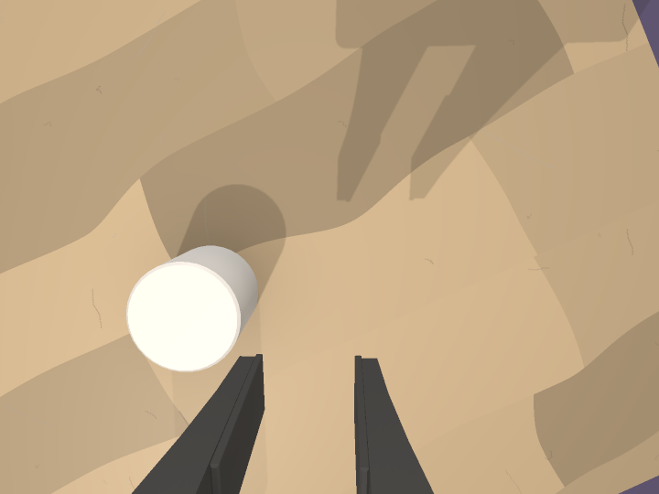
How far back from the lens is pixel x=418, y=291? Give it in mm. about 208 mm
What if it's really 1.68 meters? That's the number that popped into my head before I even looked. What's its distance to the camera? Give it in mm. about 208 mm
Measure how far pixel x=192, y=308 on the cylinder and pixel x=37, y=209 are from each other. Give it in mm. about 100 mm
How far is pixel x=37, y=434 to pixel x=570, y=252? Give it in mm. about 275 mm
